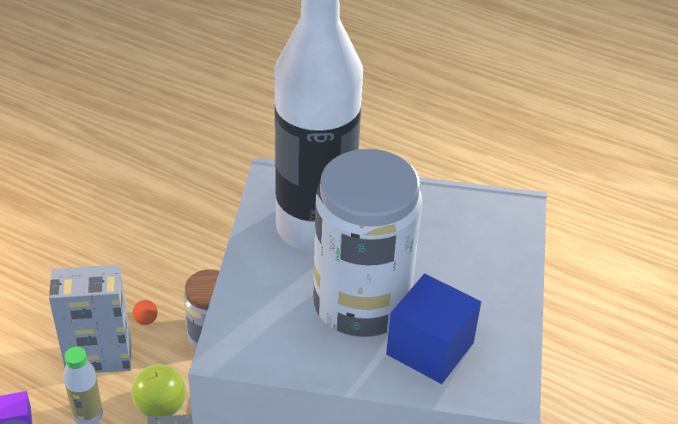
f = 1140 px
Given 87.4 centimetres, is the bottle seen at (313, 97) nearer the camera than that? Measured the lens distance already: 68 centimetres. yes
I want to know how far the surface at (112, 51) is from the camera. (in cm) 166.5 centimetres
